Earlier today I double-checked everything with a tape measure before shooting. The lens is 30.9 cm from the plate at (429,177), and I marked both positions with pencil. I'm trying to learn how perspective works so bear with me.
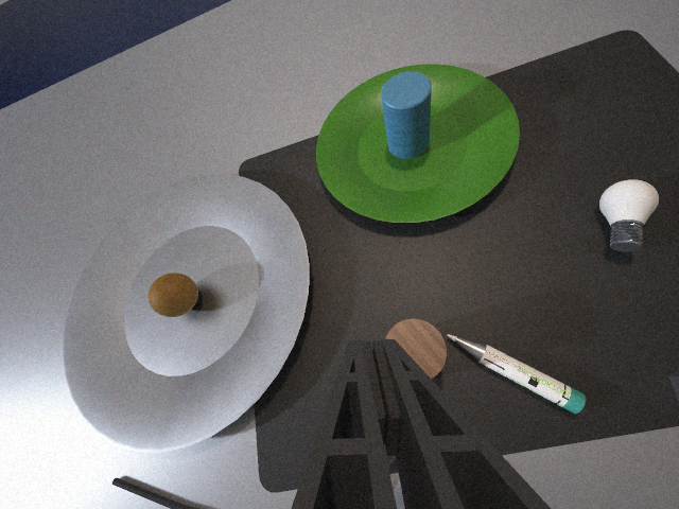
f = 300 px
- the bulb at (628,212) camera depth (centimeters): 23
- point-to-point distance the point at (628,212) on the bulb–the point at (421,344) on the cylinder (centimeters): 19
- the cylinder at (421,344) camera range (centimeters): 20.5
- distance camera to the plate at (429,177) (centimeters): 30.9
